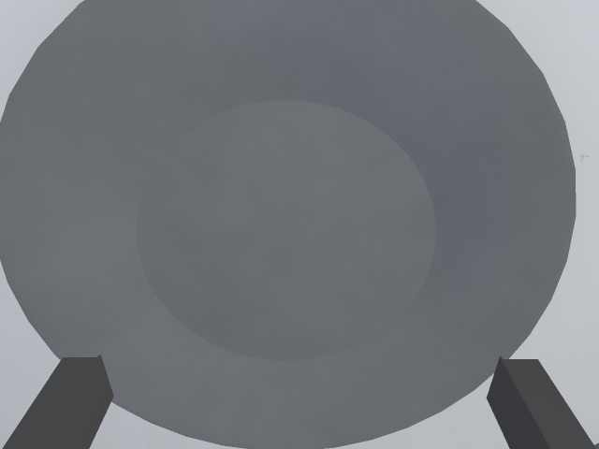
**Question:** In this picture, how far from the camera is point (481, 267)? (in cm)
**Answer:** 18 centimetres

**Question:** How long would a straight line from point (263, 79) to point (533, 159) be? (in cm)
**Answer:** 10 centimetres

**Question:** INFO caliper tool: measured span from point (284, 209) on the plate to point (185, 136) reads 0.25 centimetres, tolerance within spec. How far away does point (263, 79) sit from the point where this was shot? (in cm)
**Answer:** 14 centimetres

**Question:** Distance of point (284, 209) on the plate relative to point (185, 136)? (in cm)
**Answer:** About 5 centimetres, going by the photo. Is 0.25 centimetres a typo?

